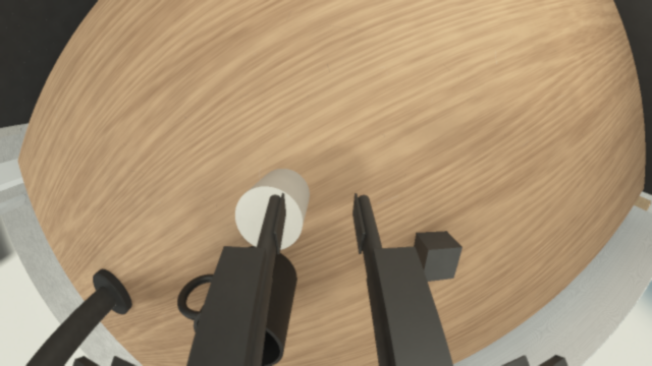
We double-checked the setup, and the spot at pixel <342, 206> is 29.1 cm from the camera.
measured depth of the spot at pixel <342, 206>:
29.1 cm
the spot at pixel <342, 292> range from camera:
32.4 cm
